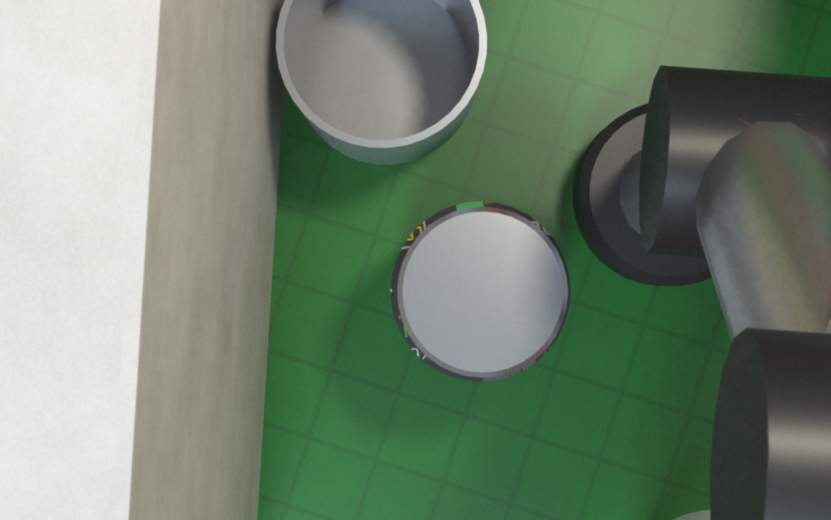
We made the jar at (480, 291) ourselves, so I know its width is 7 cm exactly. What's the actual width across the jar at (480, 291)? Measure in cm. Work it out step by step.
Physical size = 7.0 cm (from the question)
So the width is 7.0 cm.
